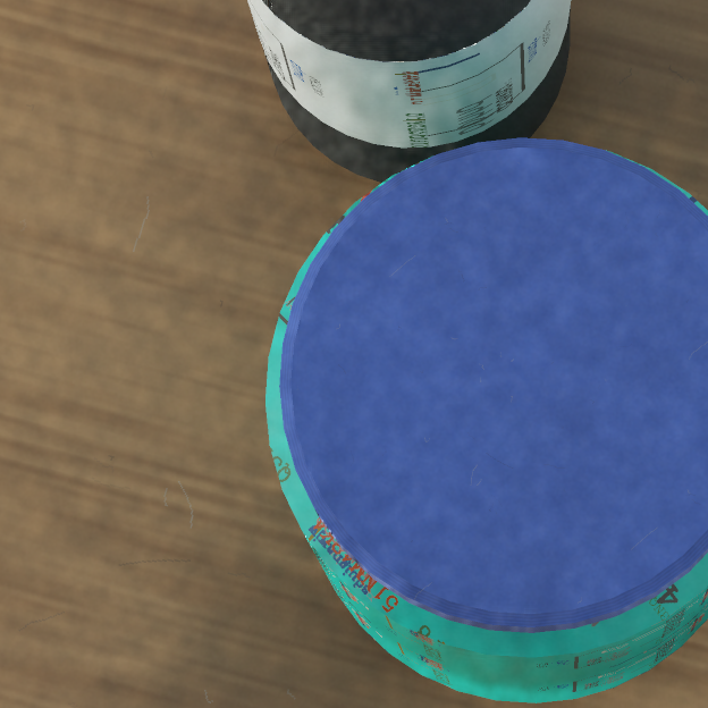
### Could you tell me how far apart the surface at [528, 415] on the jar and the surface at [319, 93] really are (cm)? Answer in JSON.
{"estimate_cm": 10.7}

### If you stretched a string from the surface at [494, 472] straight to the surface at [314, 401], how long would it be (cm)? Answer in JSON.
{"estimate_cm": 3.1}

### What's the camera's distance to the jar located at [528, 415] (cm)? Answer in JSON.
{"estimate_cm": 69.3}

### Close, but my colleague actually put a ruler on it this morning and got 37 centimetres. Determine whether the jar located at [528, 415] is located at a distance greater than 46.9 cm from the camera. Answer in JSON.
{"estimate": false}

